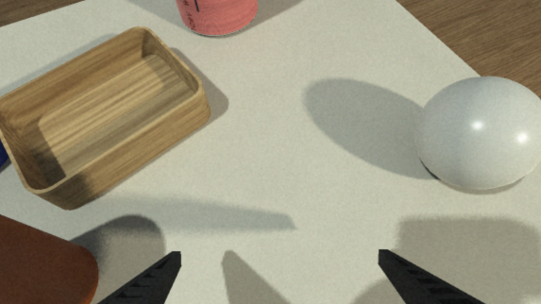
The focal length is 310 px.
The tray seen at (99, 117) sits 24 cm from the camera.
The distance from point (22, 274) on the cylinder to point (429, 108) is 22.1 cm.
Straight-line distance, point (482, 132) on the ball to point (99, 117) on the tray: 25.5 cm.
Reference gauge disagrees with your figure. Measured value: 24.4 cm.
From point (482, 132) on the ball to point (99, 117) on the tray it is 24.4 cm.
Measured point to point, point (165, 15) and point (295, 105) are 15.8 cm apart.
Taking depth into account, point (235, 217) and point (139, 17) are 21.7 cm apart.
